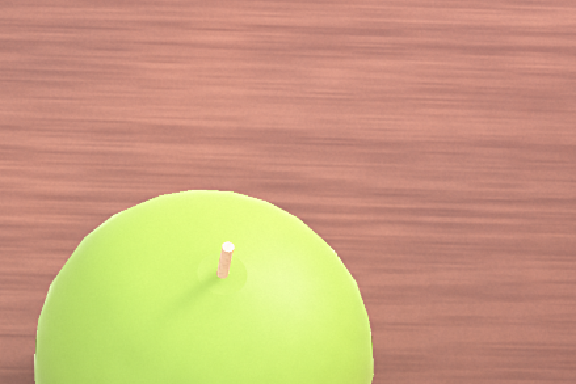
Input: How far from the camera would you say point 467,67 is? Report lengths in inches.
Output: 35.1 in
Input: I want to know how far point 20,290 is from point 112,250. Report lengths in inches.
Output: 2.7 in
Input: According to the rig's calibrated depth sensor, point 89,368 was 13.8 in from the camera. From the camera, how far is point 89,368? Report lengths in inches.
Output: 13.8 in
